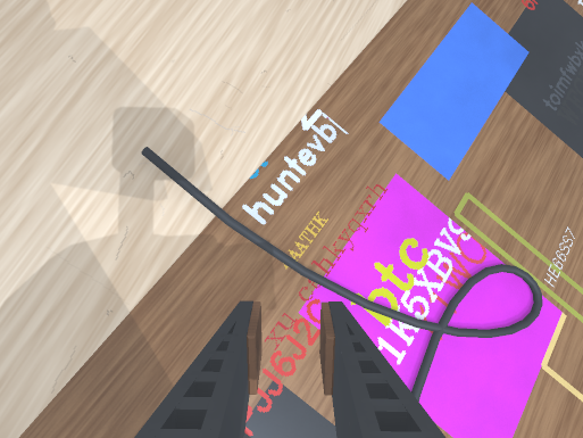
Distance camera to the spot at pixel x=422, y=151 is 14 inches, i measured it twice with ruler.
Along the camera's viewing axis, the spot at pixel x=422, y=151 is 14 inches out.
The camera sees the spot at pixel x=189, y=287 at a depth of 11 inches.
